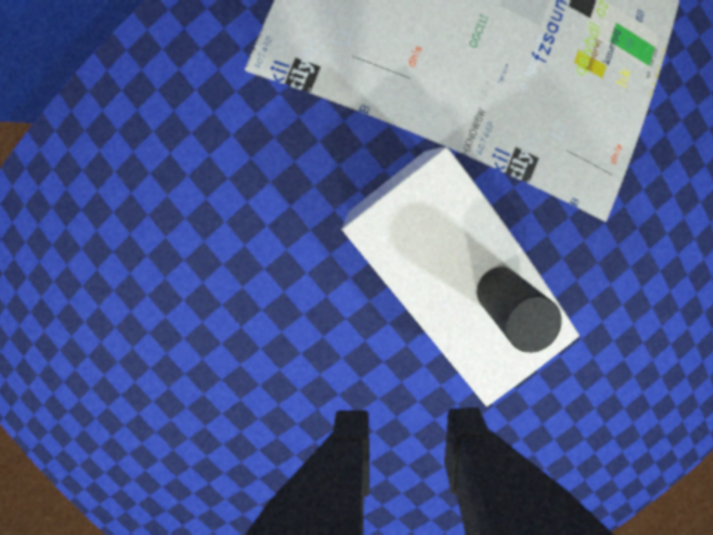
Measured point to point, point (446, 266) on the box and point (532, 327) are 0.07 m apart.
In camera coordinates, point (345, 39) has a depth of 0.31 m.
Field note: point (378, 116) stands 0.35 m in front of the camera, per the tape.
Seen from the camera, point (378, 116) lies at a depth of 0.35 m.
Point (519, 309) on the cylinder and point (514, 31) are 0.25 m apart.
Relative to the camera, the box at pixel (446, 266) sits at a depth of 0.27 m.
